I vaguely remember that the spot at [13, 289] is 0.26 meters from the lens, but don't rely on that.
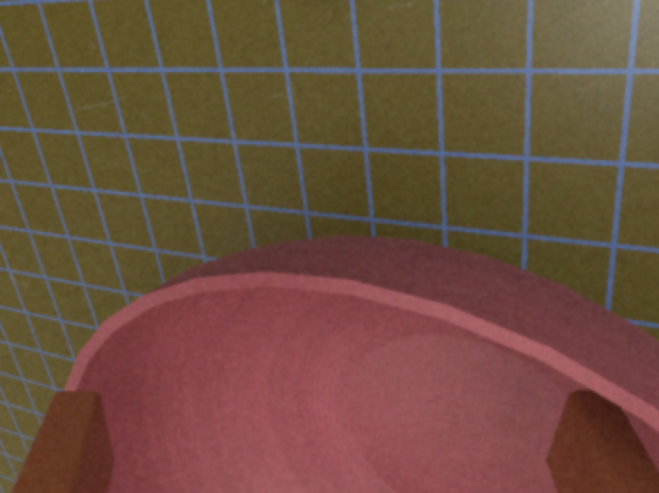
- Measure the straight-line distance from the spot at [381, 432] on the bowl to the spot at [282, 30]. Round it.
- 0.13 meters or so.
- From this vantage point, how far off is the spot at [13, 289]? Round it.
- About 0.29 meters.
